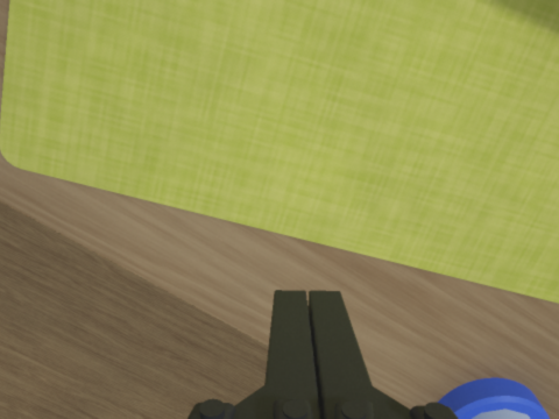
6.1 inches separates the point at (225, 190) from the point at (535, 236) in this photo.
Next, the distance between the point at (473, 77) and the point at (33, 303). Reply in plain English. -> I get 37.4 inches.
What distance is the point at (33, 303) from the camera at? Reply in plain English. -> It's 38 inches away.
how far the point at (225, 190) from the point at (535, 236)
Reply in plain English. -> It comes to 6.1 inches.
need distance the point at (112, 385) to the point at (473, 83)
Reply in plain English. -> Straight line: 40.2 inches.
